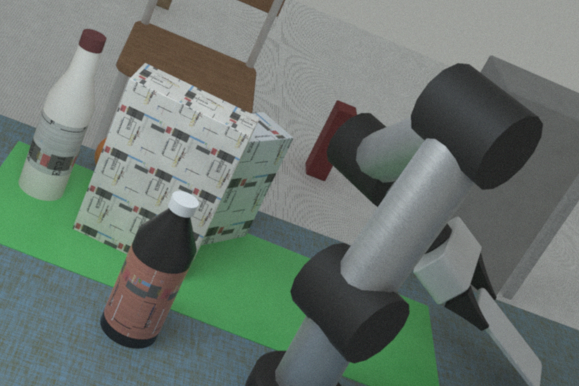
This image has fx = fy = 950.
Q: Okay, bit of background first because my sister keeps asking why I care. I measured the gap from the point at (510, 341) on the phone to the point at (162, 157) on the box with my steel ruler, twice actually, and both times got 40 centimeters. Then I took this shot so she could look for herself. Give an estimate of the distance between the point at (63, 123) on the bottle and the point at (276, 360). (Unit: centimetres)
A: 28.9
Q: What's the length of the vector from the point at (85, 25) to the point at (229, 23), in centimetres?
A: 72.1
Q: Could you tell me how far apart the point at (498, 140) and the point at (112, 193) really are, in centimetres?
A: 36.9
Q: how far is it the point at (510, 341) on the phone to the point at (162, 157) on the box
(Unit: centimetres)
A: 40
